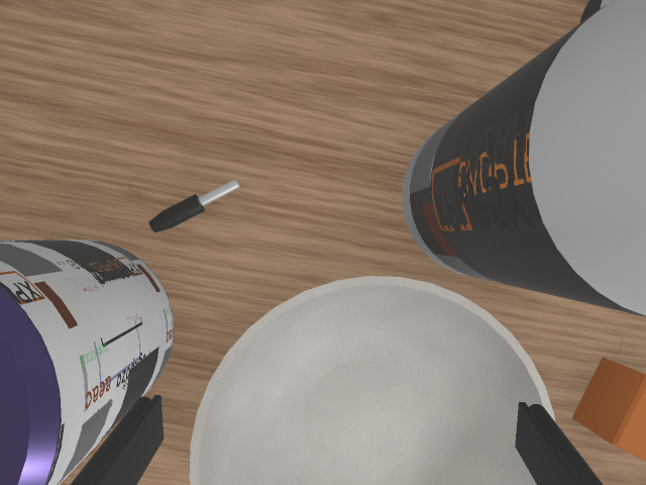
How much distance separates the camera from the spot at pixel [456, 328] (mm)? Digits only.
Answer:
196
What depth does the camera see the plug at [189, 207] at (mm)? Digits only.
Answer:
205
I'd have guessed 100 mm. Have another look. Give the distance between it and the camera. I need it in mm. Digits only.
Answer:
205
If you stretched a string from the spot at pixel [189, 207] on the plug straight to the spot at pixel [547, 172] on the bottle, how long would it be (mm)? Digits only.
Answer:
148
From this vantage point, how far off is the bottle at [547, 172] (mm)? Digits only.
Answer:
93
